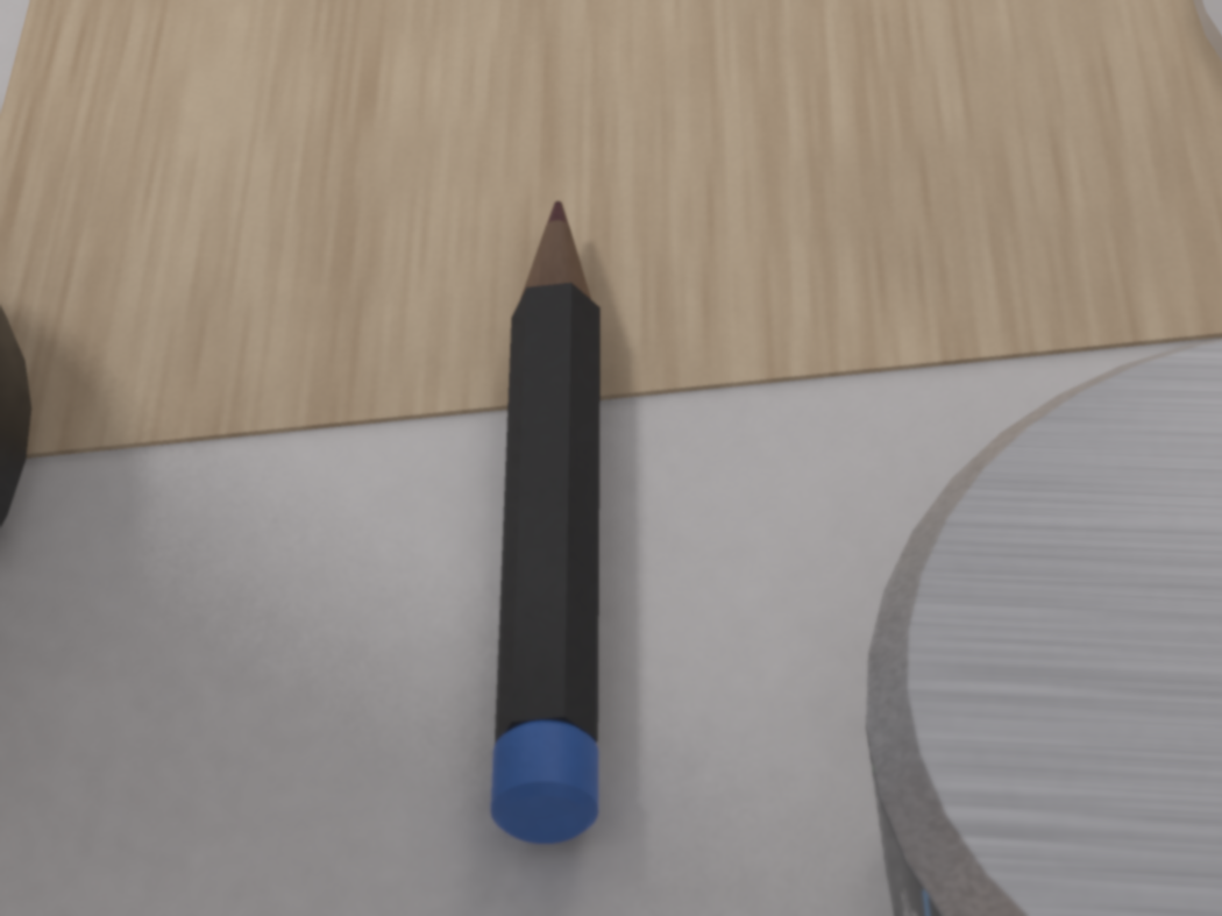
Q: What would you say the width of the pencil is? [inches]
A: 0.4
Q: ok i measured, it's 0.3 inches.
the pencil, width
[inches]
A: 0.3
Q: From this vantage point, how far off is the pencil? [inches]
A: 7.6
